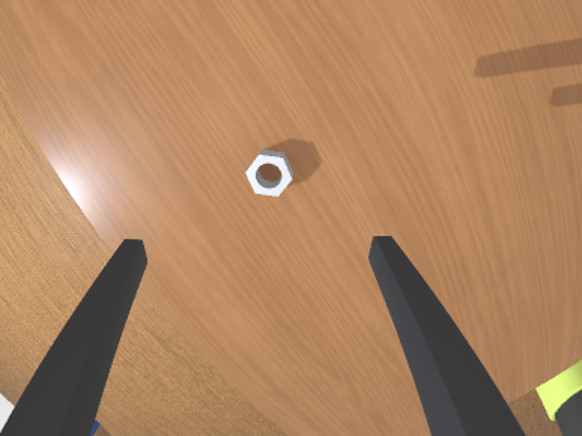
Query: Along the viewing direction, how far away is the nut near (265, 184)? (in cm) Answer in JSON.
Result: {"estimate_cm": 21.4}
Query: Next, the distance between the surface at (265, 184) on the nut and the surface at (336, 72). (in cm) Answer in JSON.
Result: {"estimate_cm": 8.4}
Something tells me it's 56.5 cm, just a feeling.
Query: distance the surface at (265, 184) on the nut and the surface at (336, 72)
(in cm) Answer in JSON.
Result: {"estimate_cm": 8.4}
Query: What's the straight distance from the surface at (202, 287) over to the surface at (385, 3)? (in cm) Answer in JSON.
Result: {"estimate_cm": 24.9}
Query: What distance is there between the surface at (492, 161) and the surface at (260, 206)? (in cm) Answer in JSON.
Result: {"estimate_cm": 16.9}
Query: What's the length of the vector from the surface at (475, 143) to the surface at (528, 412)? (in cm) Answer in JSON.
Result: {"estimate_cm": 277.6}
